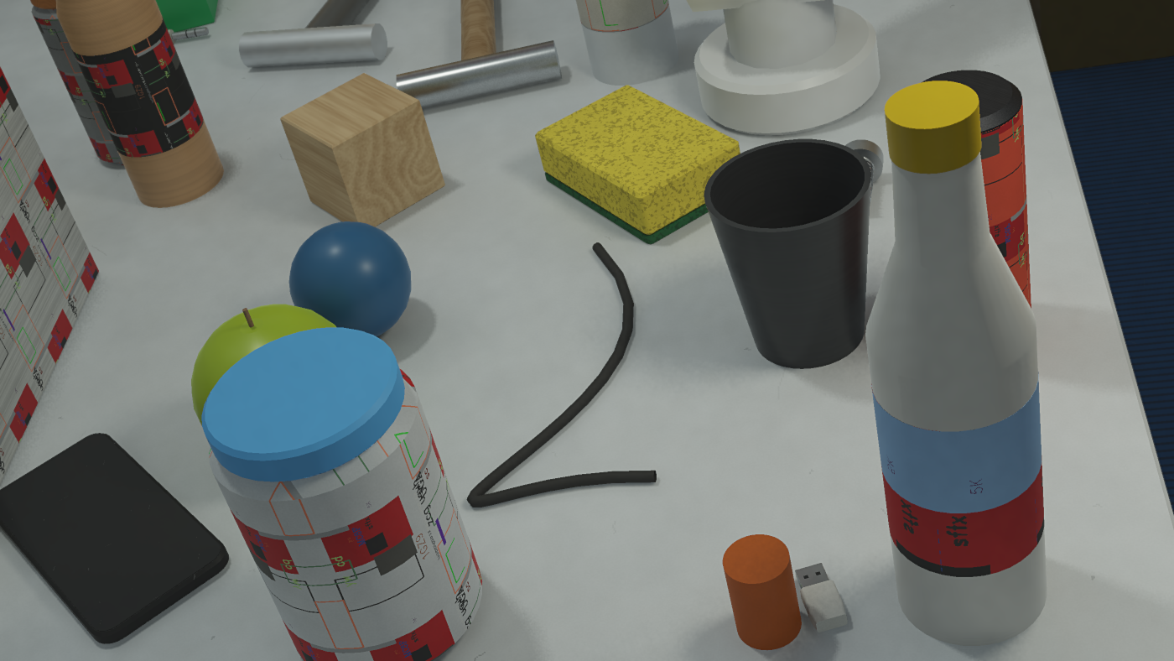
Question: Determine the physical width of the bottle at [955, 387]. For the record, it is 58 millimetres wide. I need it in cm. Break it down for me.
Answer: True size = 5.8 cm (as stated)
Answer: 5.8 cm
